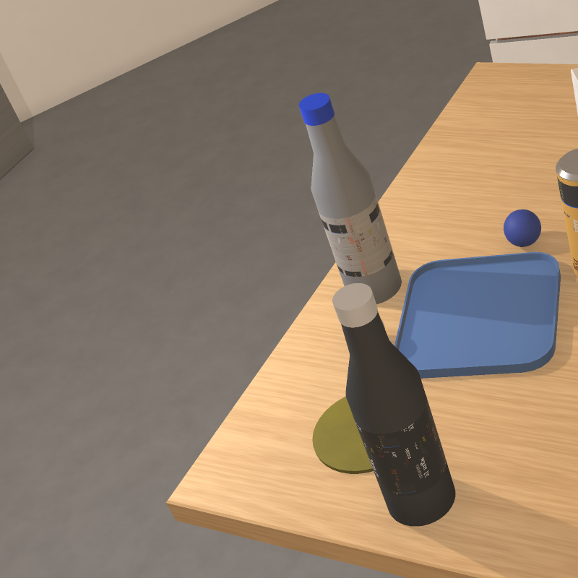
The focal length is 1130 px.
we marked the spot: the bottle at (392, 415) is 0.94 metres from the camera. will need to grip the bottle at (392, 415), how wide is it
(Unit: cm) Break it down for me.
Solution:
Depth ≈ 94.0 cm, as given
Opposite edges: (353, 416), (424, 392)
Apparent size = √((424 - 353)² + (416 - 392)²) = 75 px
True size = depth · apparent size / focal length = 94.0 · 75 / 1130 = 6.2 cm
